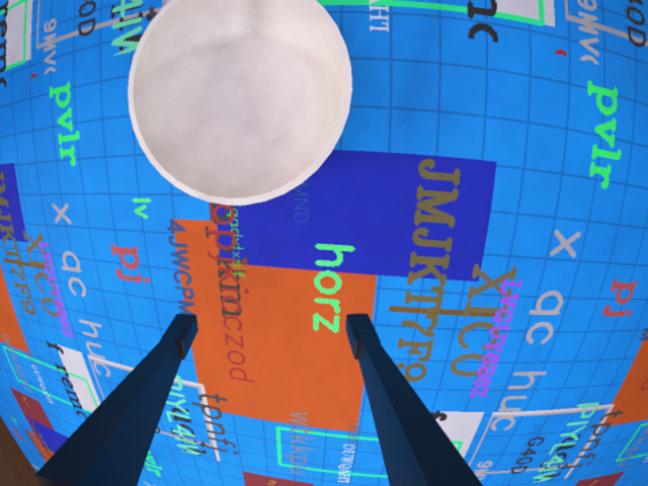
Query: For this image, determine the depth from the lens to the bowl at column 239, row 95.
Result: Approximately 0.17 metres
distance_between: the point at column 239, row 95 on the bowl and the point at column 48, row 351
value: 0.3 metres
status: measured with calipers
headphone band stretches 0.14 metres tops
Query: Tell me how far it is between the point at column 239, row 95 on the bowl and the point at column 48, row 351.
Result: 0.3 metres
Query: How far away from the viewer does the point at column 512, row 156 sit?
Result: Approximately 0.167 metres
